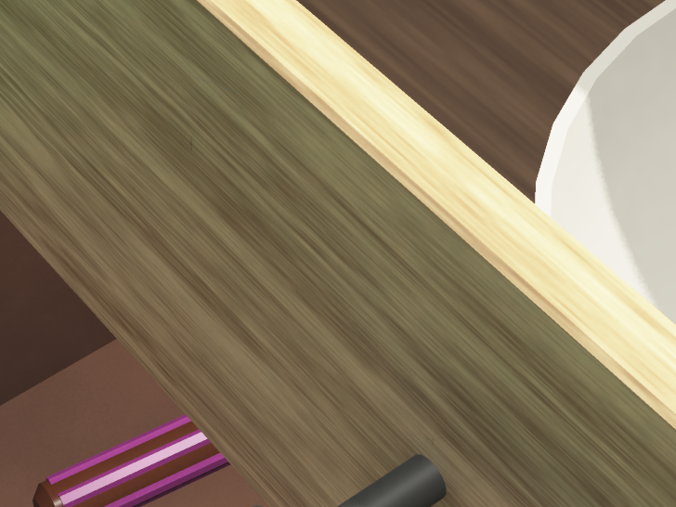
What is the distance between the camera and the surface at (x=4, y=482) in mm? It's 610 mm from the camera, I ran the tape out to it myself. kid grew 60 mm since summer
610 mm

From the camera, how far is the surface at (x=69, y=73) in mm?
403 mm

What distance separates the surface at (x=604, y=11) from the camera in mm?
549 mm

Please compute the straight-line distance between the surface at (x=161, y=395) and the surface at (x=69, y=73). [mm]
250 mm

